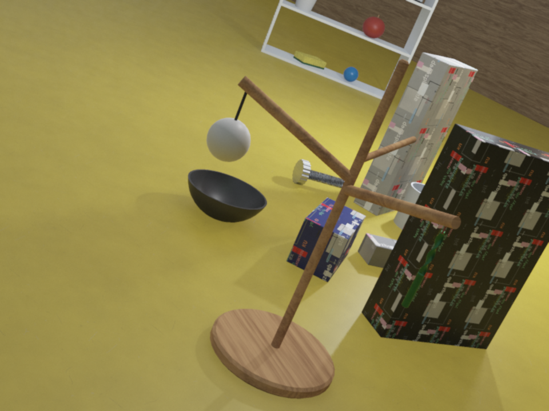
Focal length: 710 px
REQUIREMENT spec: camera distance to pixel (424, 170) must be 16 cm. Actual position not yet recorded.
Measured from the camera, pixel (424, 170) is 145.5 cm away.
